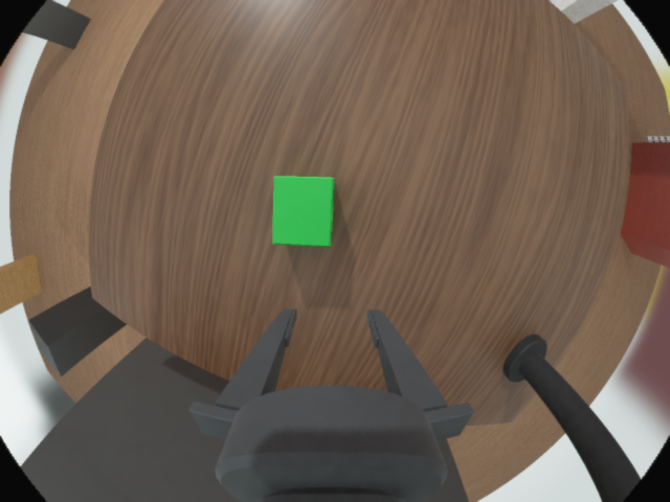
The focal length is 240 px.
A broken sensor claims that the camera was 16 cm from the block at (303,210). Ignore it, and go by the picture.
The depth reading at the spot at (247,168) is 22.8 cm.
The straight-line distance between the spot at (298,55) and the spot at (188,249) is 25.7 cm.
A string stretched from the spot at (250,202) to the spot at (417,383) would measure 22.3 cm.
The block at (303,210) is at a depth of 19.5 cm.
